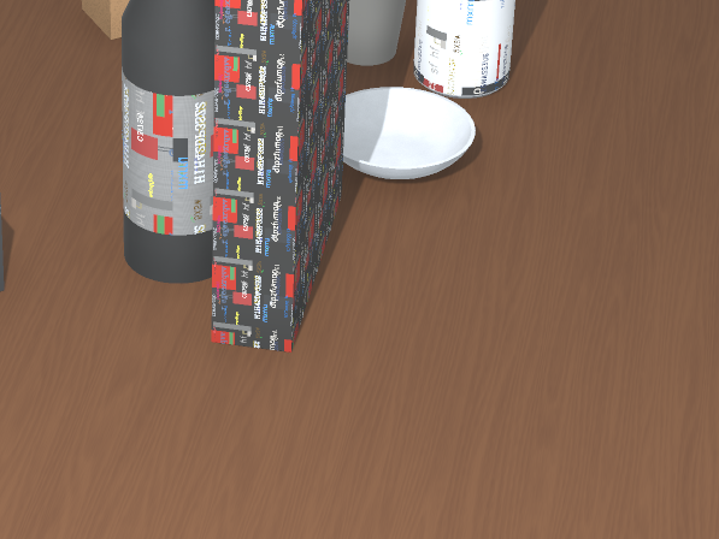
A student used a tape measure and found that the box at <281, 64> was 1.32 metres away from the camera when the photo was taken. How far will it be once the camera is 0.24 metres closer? Going by the figure you gave, it's 1.08 metres.
